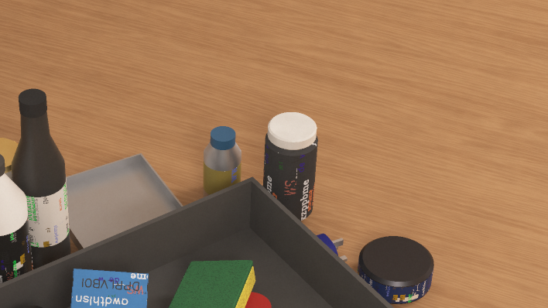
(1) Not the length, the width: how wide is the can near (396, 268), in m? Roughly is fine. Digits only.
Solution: 0.1
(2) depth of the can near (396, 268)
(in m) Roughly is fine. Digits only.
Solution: 1.7
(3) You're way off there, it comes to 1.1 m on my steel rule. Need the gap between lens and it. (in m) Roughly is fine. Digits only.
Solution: 1.1
